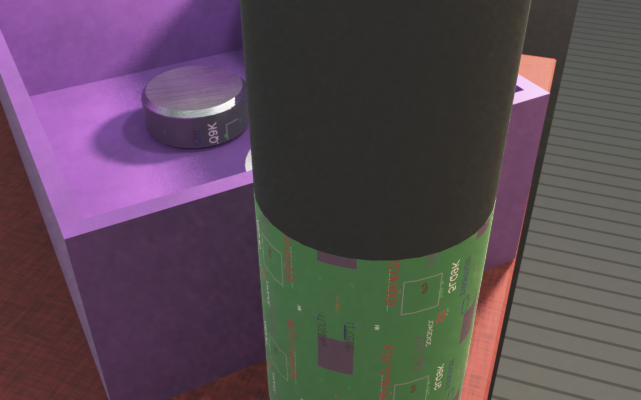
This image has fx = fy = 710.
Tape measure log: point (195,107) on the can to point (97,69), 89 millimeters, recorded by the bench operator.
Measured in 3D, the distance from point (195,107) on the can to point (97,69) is 89 millimeters.
